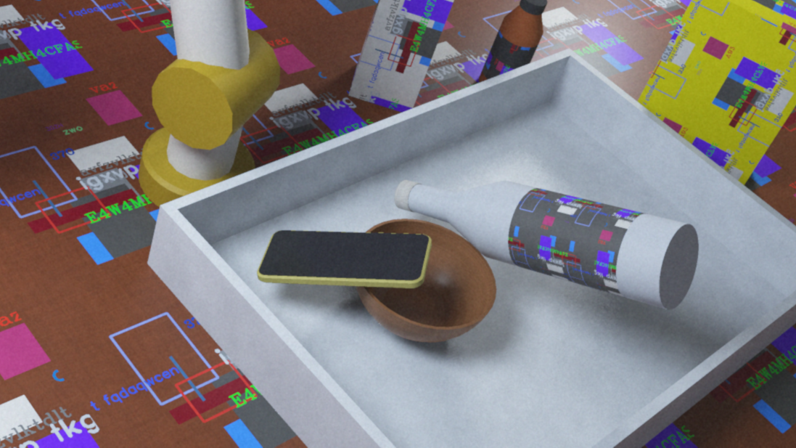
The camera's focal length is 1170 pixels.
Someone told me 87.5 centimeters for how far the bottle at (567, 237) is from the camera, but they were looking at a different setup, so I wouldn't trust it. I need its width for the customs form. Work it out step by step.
Depth ≈ 106.5 cm
Endpoints: (534, 270), (556, 192)
Size in pixels = sqrt((556 - 534)^2 + (270 - 192)^2) = 81 px
Actual size = depth * size in pixels / focal length = 106.5 * 81 / 1170 = 7.4 cm
